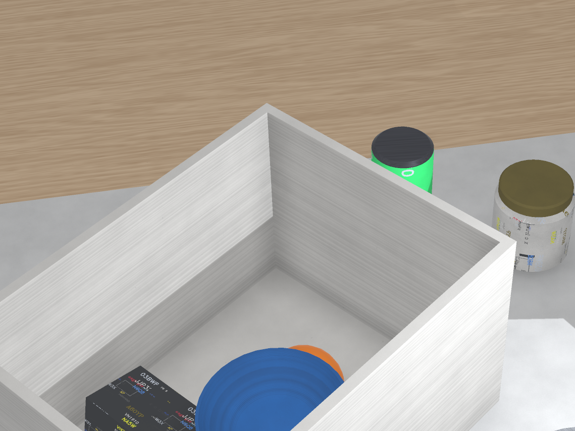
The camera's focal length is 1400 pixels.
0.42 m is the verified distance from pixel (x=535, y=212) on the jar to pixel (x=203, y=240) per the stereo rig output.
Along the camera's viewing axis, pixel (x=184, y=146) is 3.67 m out.
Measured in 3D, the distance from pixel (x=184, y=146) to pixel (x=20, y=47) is 0.67 m.
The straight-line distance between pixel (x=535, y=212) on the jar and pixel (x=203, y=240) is 0.42 m.
